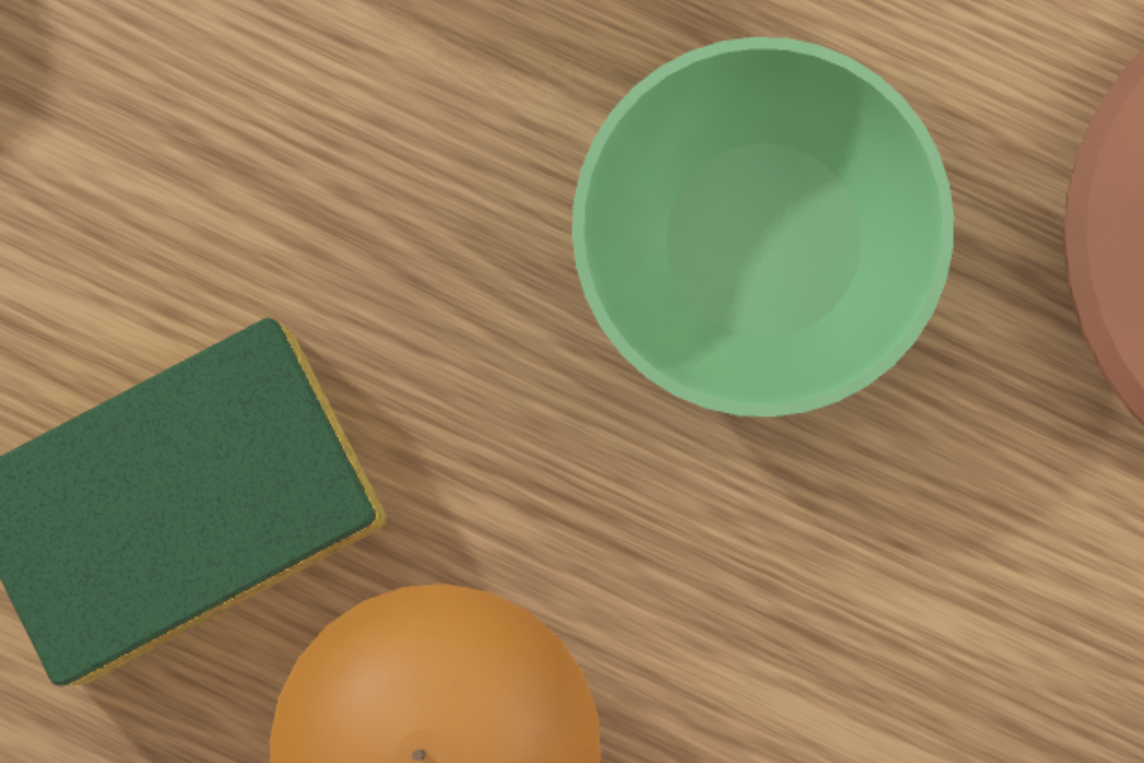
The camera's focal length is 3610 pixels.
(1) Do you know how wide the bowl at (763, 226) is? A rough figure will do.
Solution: around 10 centimetres
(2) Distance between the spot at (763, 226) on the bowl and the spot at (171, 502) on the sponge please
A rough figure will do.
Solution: around 17 centimetres
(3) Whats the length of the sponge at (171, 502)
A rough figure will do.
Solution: around 9 centimetres
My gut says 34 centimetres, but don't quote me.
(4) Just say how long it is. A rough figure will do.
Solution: around 9 centimetres
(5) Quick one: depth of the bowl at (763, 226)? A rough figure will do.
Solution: around 94 centimetres
